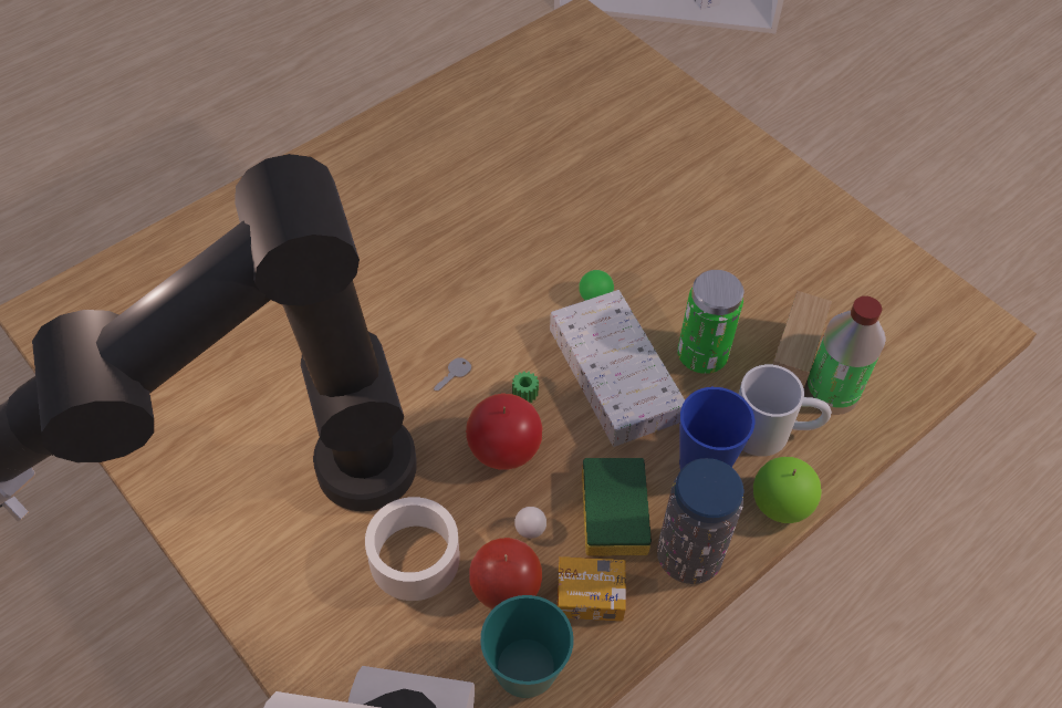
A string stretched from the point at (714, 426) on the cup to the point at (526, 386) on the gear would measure 0.22 meters.
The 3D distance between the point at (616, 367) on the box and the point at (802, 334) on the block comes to 0.22 meters.
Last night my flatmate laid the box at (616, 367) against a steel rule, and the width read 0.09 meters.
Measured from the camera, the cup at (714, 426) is 1.19 meters away.
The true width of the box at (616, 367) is 0.09 meters.
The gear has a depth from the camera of 1.26 meters.
